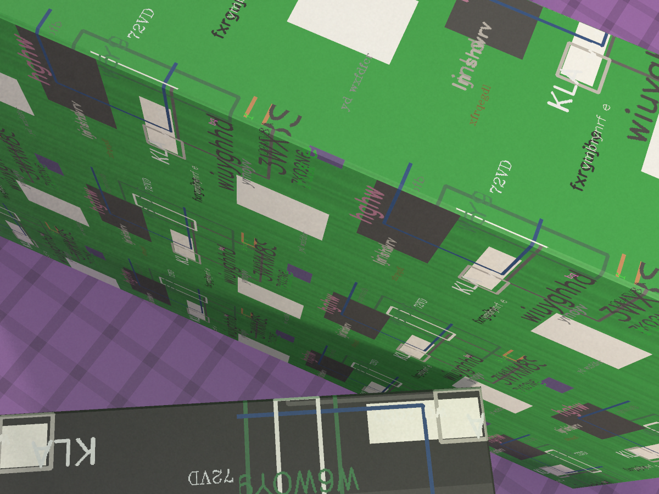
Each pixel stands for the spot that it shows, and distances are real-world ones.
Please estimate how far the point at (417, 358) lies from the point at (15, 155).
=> 0.135 m
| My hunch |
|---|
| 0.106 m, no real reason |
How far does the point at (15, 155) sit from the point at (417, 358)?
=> 0.135 m
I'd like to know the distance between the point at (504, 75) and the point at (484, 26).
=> 0.012 m
